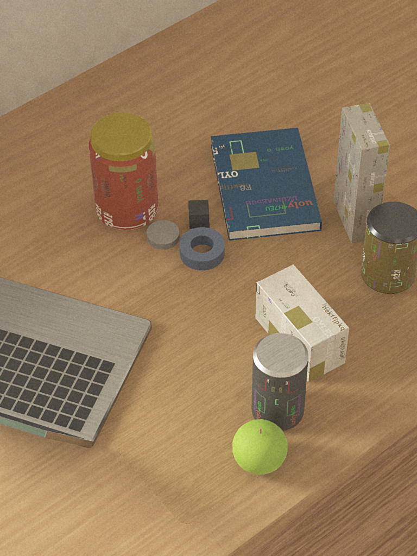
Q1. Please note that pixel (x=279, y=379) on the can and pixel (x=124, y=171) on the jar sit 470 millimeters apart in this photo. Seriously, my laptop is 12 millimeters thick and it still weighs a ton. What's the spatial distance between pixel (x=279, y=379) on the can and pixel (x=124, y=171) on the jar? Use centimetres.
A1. 47

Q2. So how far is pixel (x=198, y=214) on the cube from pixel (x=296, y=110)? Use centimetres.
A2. 34

